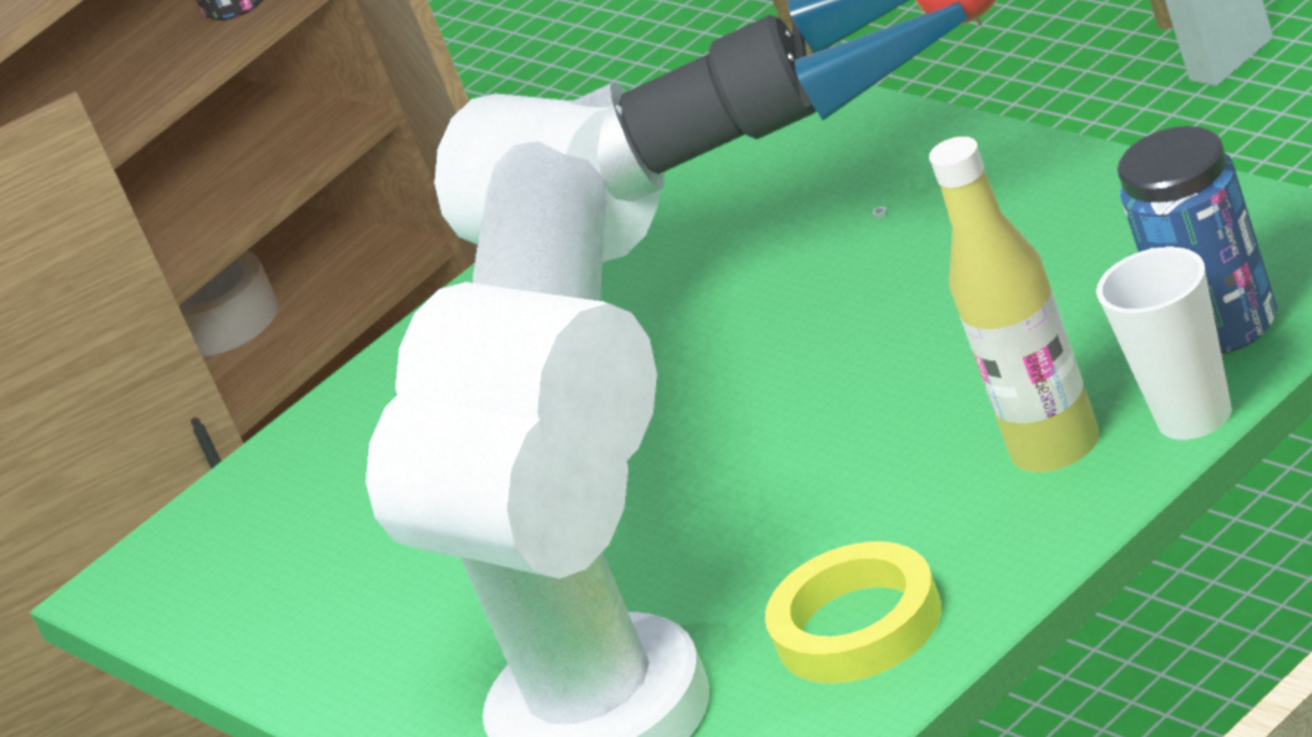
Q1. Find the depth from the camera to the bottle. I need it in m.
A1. I'd estimate 2.47 m.

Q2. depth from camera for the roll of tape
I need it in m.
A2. Around 2.41 m.

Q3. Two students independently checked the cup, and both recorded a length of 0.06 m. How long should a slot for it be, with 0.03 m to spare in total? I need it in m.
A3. That would be 0.09 m.

